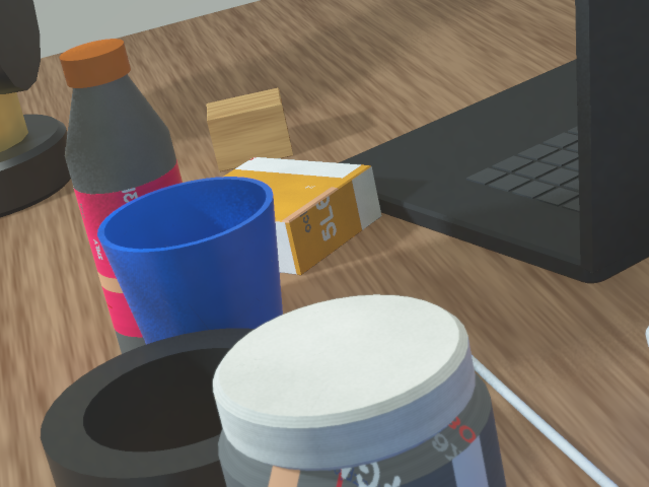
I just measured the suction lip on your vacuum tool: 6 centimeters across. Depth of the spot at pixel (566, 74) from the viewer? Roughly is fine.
93 centimeters
